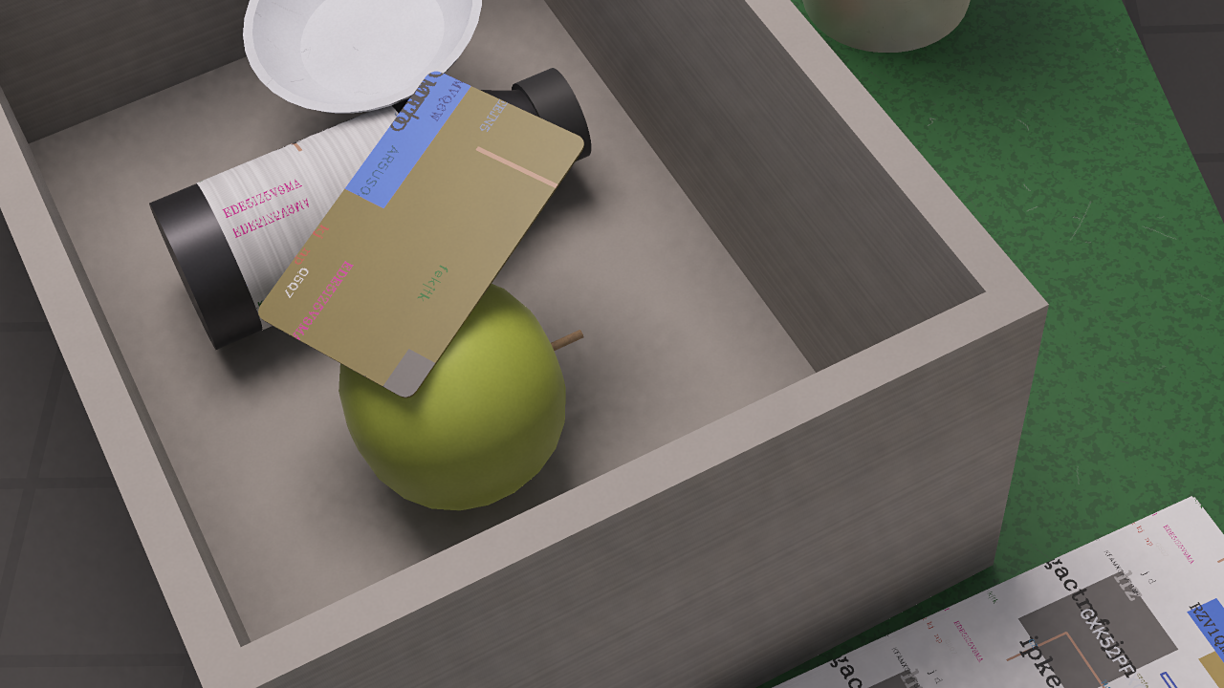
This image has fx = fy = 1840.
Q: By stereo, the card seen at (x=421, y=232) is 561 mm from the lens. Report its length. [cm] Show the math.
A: Distance from the camera = 56.1 cm, as given
Edges: (332, 358), (507, 103)
Size in the image = sqrt((507 - 332)^2 + (358 - 103)^2) = 309 px
Actual size = distance from the camera * size in the image / focal length = 56.1 * 309 / 1840 = 9.4 cm
